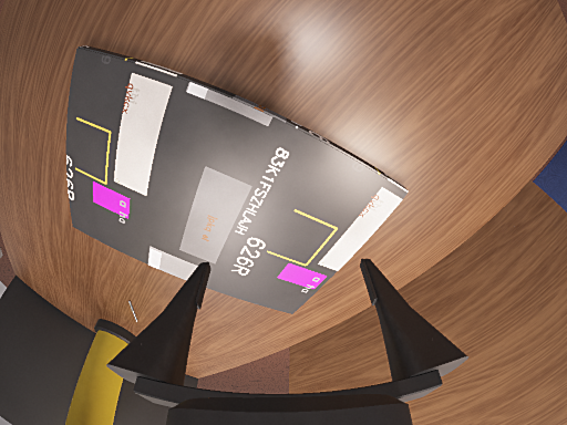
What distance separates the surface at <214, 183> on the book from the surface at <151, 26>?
roughly 11 cm
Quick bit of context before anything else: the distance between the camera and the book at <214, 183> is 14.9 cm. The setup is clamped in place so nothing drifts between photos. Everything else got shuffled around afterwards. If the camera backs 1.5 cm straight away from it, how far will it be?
It works out to 16.4 cm.
